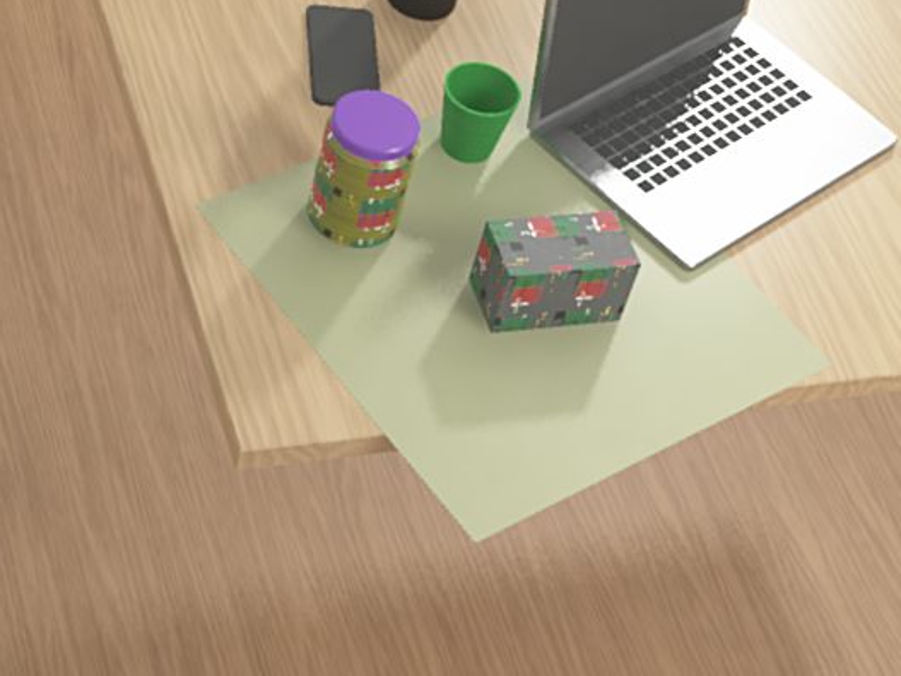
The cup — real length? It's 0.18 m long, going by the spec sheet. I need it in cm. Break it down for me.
True size = 18.0 cm, as given
So the length is 18.0 cm.
